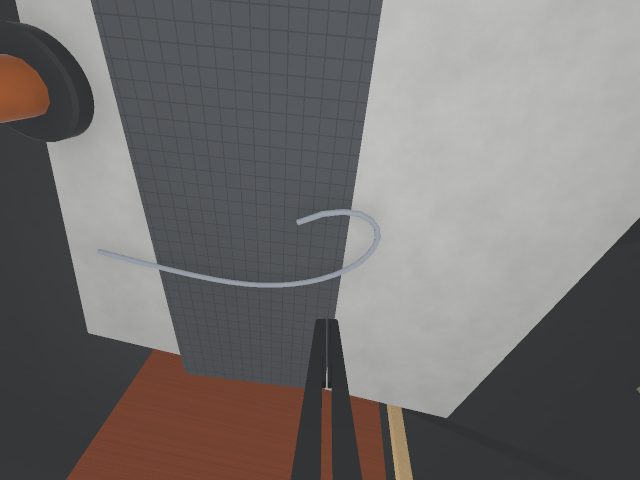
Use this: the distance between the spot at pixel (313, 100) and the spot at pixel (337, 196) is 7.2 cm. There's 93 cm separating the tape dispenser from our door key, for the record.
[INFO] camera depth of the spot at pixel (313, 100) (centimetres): 20
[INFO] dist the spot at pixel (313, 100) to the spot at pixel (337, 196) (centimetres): 7.2
